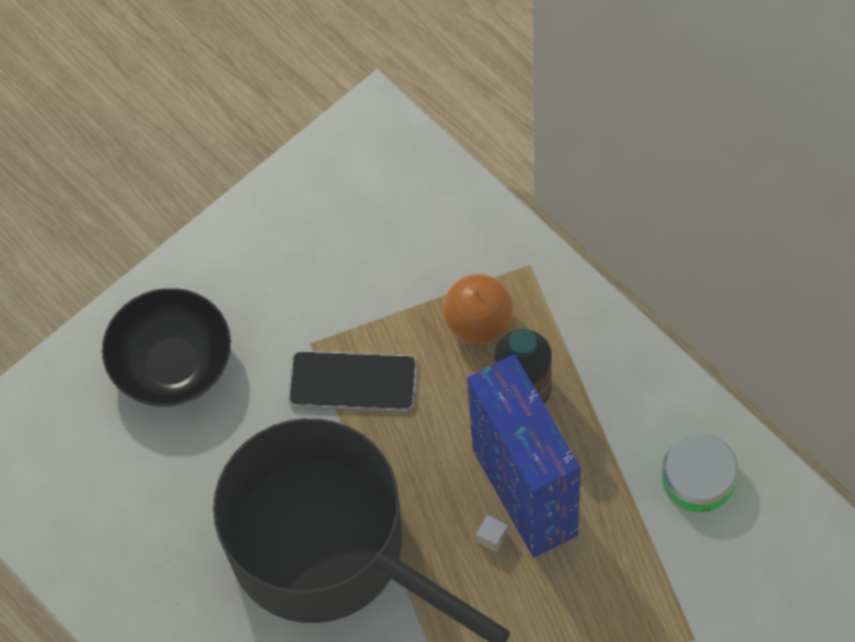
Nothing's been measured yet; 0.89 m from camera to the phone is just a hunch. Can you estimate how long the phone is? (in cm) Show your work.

Distance: about 277.0 cm
Edge pixels: (290, 379), (415, 384)
Span in pixels = sqrt((415 - 290)^2 + (384 - 379)^2) = 125 px
Focal length: about 2420 px
Physical span = distance * span in pixels / focal length = 277.0 * 125 / 2420 = 14.3 cm
